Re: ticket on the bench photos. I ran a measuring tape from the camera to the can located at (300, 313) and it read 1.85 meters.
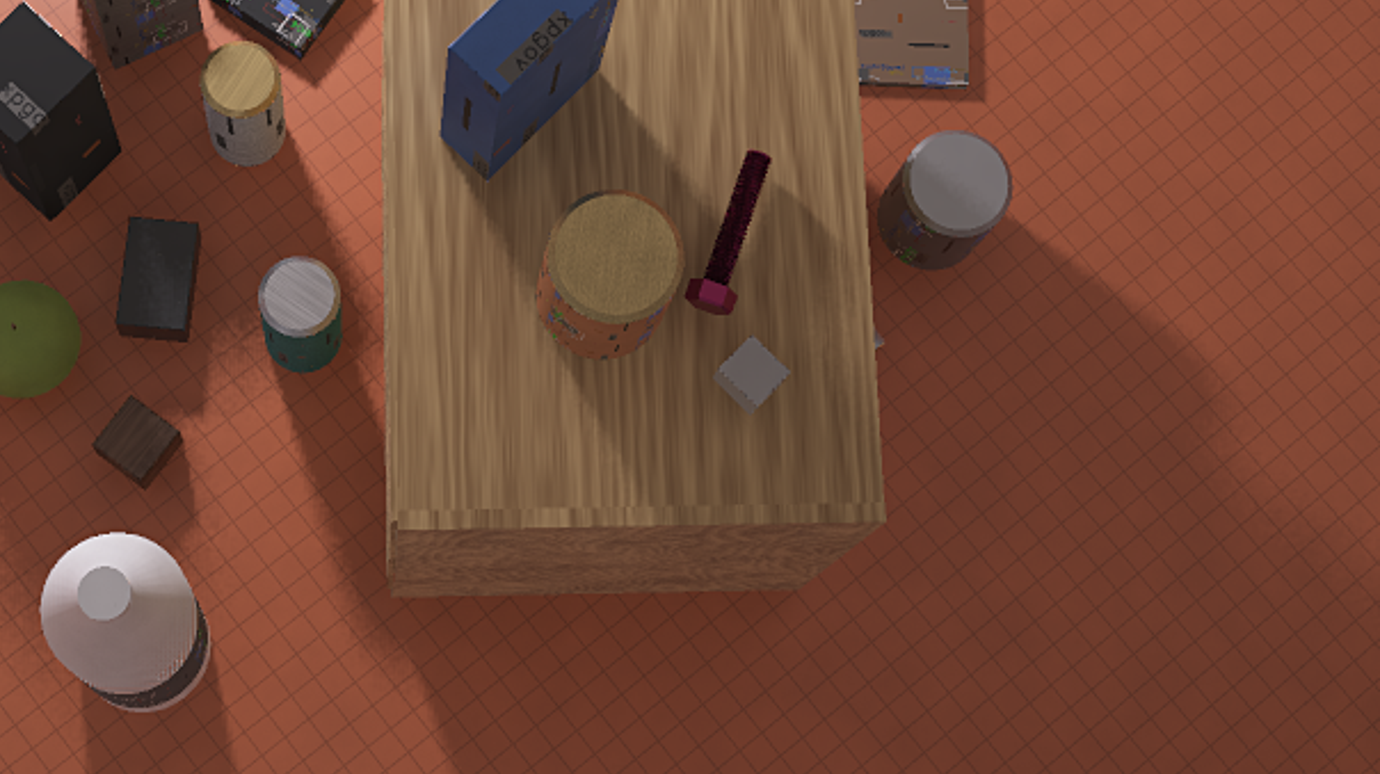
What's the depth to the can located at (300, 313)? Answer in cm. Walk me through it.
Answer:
Depth ≈ 185.0 cm, as given
Answer: 185.0 cm
